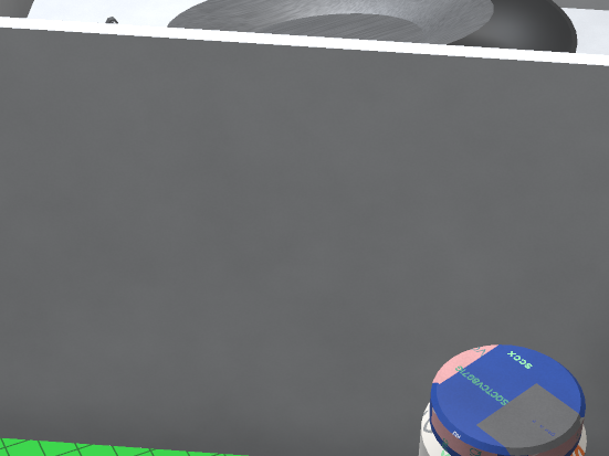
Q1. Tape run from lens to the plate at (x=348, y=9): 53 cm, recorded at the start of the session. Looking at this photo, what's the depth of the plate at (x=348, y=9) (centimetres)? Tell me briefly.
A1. From what you told me, 53 cm.

